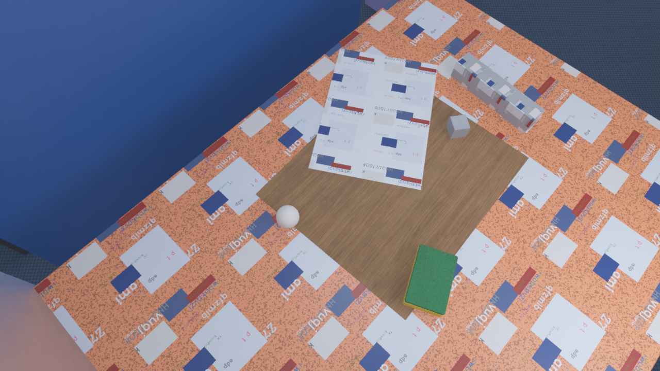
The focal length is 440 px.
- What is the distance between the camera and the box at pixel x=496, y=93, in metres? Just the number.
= 0.841
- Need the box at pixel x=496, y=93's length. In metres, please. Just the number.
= 0.191
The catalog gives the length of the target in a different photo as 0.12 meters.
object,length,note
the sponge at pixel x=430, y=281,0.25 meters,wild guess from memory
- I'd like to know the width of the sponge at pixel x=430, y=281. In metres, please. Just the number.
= 0.067
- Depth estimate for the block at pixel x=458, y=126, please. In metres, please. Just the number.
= 0.821
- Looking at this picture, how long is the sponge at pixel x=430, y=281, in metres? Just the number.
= 0.102
